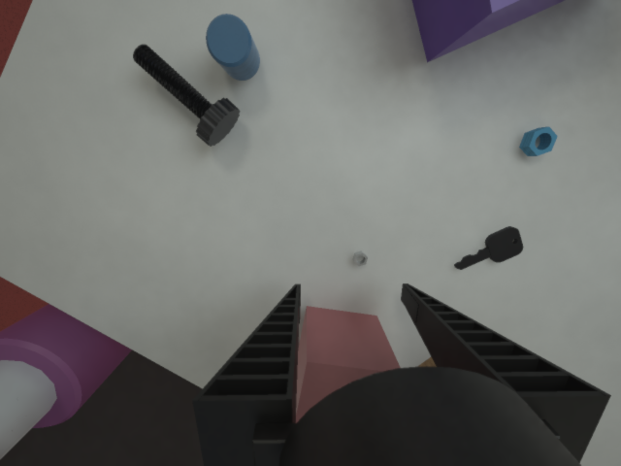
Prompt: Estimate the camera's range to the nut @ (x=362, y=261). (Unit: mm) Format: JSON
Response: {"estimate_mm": 196}

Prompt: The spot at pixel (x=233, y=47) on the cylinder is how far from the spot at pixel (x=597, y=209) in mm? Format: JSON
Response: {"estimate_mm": 271}

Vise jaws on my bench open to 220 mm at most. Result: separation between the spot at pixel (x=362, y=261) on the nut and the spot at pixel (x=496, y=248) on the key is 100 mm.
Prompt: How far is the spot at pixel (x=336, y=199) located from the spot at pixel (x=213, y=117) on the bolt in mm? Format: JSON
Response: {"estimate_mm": 91}

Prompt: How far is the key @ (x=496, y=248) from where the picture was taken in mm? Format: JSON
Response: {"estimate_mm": 191}

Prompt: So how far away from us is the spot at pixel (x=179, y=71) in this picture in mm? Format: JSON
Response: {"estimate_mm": 157}

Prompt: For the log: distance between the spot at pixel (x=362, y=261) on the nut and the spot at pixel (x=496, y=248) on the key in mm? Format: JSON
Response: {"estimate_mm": 100}

